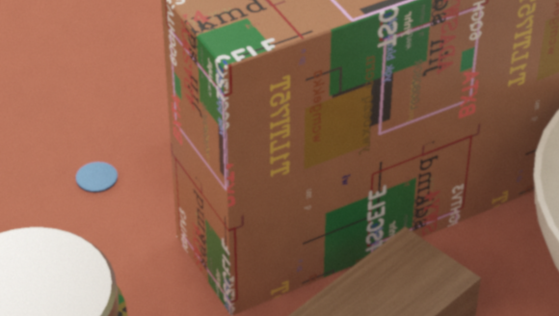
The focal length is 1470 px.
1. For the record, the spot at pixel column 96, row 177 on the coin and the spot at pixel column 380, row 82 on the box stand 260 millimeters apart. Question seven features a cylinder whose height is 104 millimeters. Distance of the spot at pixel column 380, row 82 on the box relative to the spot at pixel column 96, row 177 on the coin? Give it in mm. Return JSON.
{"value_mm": 260}
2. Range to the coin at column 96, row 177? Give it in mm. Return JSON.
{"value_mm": 1063}
